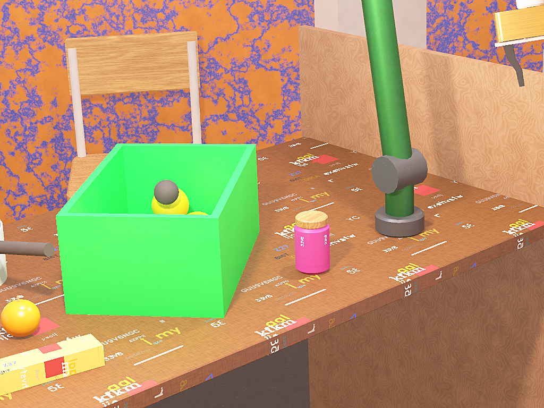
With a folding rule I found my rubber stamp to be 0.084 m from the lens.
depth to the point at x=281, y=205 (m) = 2.47
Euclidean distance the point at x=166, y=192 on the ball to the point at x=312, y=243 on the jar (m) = 0.27
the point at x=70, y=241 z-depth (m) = 1.98
